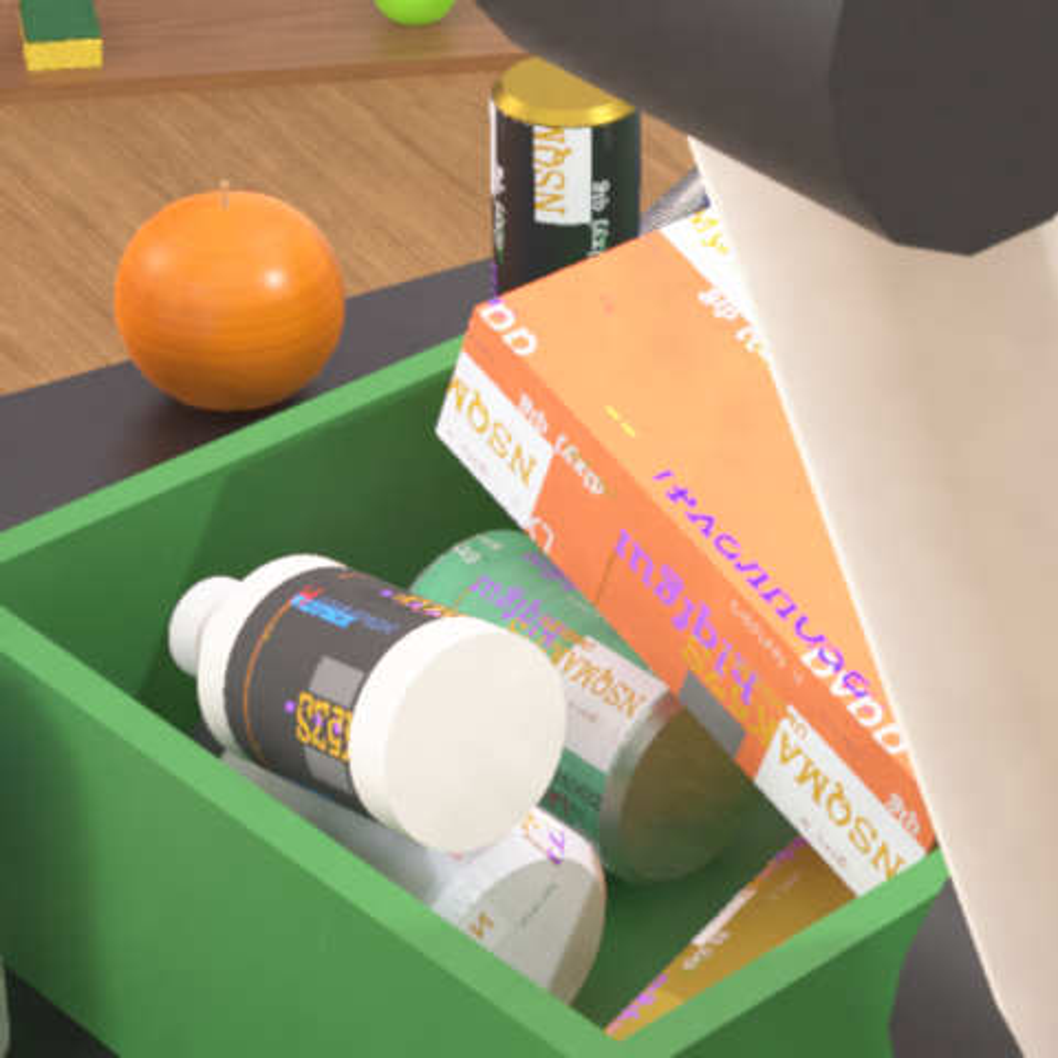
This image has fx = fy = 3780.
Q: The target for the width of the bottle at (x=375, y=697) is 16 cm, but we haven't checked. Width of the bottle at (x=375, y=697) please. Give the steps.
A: Depth ≈ 101.7 cm
Opposite edges: (322, 797), (404, 592)
Size in pixels = √((404 - 322)² + (797 - 592)²) = 221 px
Actual size = depth · size in pixels / focal length = 101.7 · 221 / 3780 = 5.9 cm
